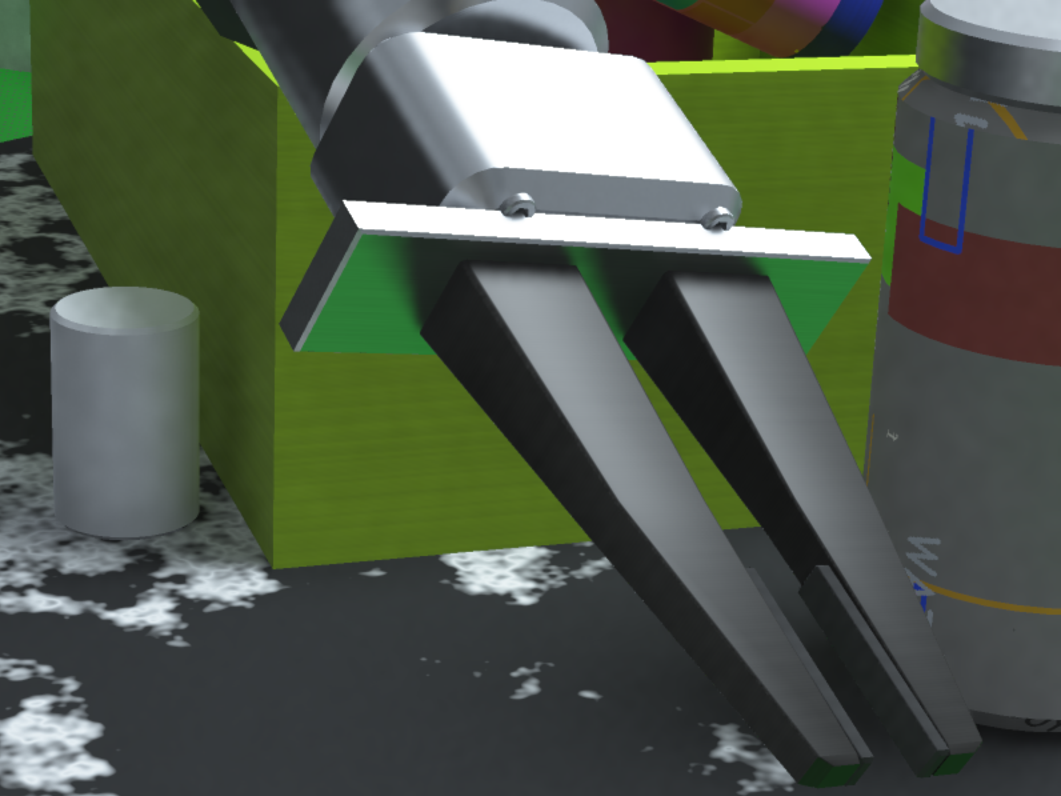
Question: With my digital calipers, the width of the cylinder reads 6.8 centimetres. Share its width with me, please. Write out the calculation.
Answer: Actual span = 6.8 cm, as given
No estimate is needed, so the answer is 6.8 cm.
